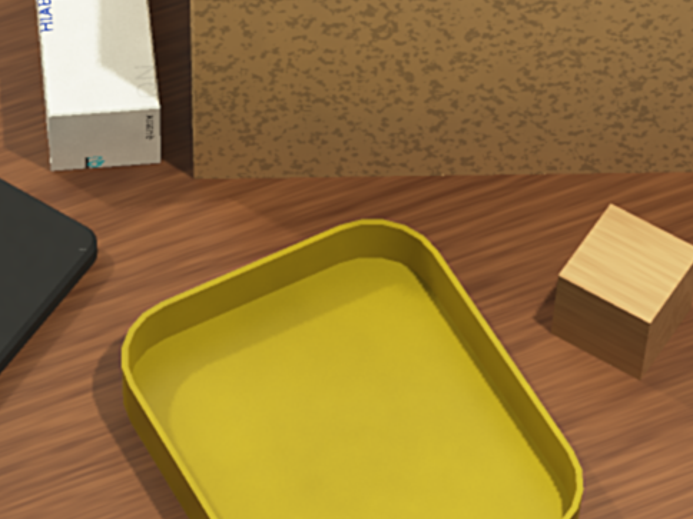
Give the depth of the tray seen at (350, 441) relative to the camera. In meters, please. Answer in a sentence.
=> Seen from the camera, the tray seen at (350, 441) lies at a depth of 1.54 m.
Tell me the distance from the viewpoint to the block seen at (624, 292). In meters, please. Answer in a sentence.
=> Measured from the camera, the block seen at (624, 292) is 1.53 m away.
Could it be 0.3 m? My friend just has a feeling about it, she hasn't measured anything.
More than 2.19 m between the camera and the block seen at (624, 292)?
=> no
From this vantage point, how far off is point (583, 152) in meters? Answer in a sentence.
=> The scene depth at point (583, 152) is 1.6 m.
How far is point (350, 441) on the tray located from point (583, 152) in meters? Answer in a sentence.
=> From point (350, 441) on the tray to point (583, 152) it is 0.17 m.
